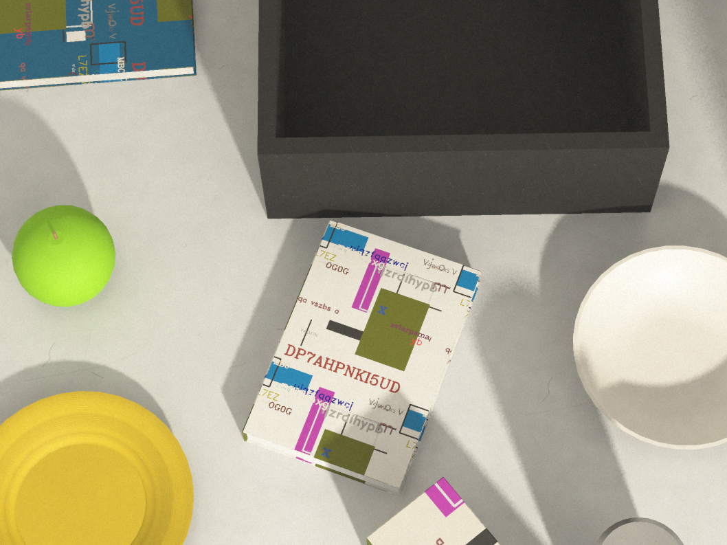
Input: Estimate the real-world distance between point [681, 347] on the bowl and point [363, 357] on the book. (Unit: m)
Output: 0.24
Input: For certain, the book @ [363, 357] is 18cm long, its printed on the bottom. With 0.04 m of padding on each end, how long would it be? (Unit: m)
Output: 0.26
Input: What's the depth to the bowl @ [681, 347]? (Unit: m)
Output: 1.49
